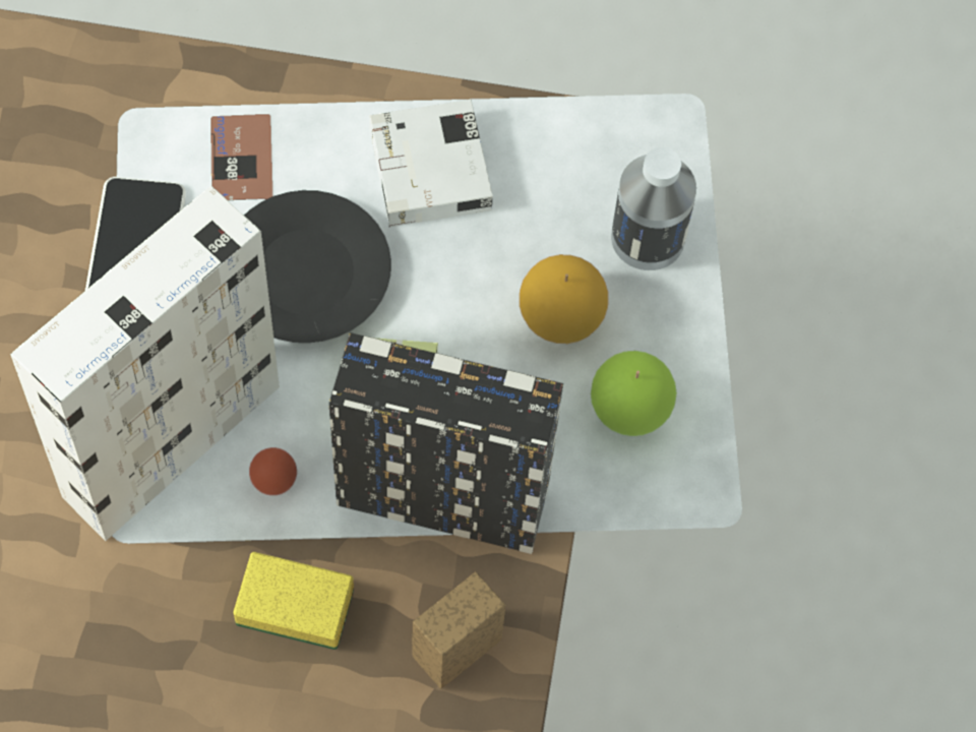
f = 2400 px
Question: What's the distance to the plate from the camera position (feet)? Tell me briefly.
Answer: 6.8 feet, roughly.

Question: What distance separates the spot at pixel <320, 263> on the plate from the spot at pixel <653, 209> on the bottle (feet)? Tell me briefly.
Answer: About 1 foot apart.

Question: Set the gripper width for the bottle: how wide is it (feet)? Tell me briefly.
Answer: 0.2 feet or so.

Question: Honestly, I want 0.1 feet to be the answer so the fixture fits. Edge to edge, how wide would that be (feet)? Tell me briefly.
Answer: Approximately 0.2 feet.

